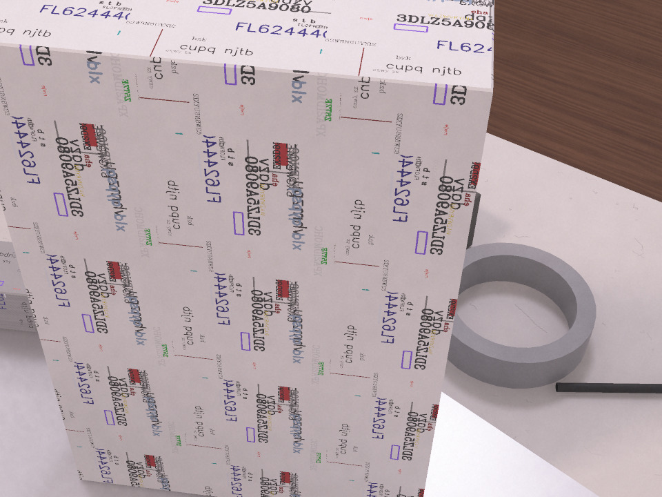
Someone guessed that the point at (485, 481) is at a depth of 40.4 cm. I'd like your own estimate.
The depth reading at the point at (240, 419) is 46.4 cm.
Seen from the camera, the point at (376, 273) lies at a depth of 38.3 cm.
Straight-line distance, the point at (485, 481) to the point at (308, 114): 27.5 cm.
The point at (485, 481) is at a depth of 52.8 cm.
